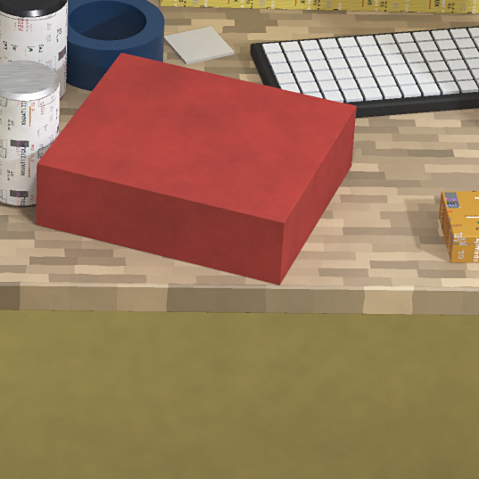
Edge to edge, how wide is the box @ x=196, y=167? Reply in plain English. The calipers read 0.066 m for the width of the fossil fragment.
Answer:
The box @ x=196, y=167 measures 0.25 m across.
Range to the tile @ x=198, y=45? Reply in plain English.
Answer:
The tile @ x=198, y=45 is at a depth of 3.07 m.
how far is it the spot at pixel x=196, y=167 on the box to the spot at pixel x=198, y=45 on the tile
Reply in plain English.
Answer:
A straight line from the spot at pixel x=196, y=167 on the box to the spot at pixel x=198, y=45 on the tile would be 0.32 m long.
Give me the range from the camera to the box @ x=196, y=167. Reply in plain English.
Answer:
In camera coordinates, the box @ x=196, y=167 has a depth of 2.77 m.
